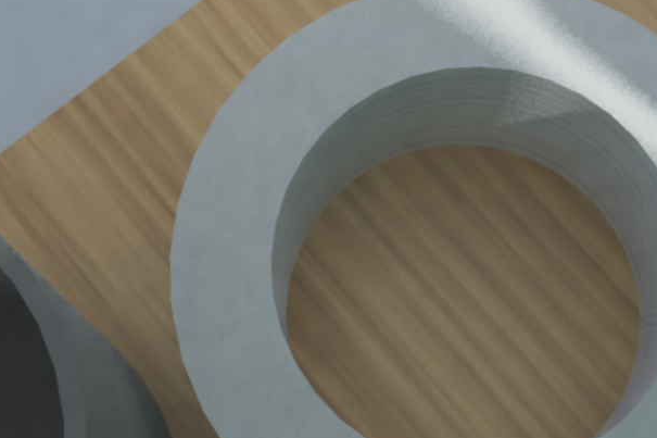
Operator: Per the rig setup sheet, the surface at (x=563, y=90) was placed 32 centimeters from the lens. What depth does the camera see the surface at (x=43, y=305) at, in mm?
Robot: Depth: 242 mm.
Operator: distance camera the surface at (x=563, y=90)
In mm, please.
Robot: That's 320 mm.
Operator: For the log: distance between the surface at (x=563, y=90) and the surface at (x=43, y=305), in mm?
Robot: I get 134 mm.
